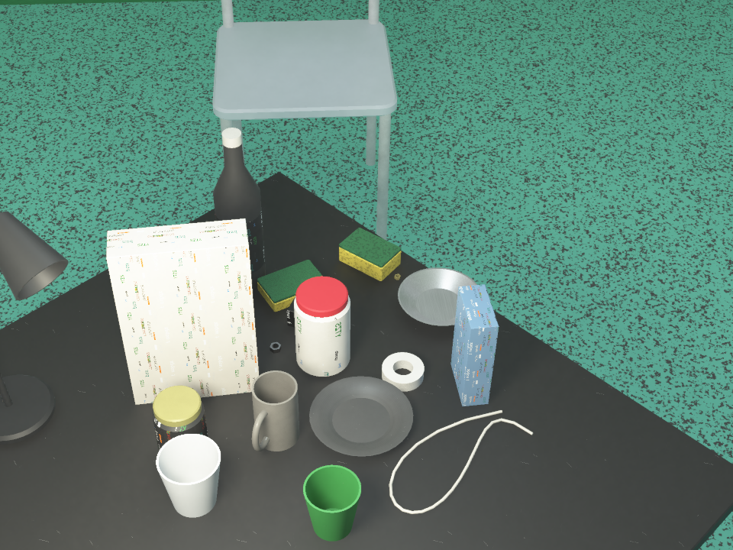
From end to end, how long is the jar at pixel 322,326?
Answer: Somewhere around 0.16 meters.
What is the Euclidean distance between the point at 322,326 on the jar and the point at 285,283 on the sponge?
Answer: Approximately 0.22 meters.
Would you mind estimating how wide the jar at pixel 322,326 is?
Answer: roughly 0.08 meters
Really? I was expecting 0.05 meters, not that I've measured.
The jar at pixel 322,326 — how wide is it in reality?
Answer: I'd estimate 0.08 meters.
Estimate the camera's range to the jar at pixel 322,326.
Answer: It's 1.61 meters away.
